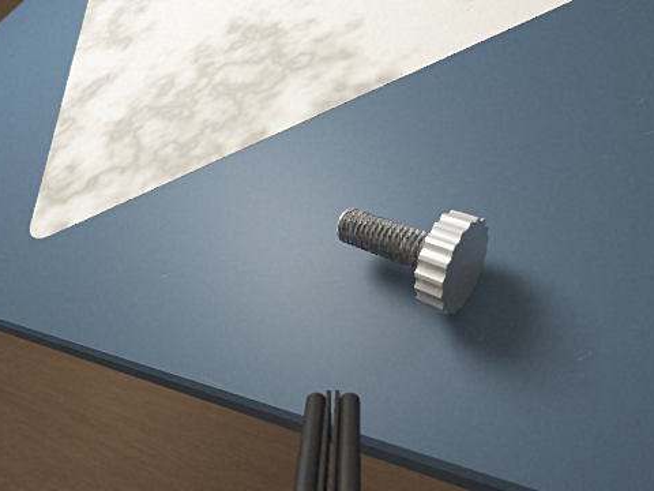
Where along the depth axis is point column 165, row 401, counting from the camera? 1.17 m
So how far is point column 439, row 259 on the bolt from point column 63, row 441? 1.37 m
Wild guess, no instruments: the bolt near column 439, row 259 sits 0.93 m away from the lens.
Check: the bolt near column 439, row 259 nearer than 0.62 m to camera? yes
